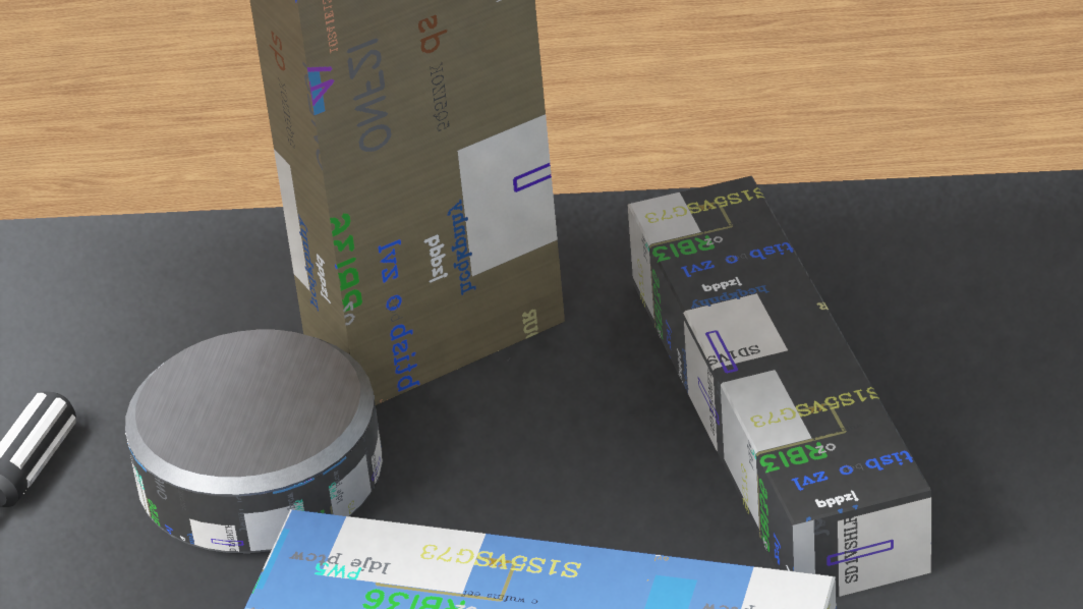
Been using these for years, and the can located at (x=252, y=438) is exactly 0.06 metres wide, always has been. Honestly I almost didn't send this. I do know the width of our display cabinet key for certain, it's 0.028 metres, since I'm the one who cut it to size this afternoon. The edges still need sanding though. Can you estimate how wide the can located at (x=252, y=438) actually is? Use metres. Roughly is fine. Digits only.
0.06
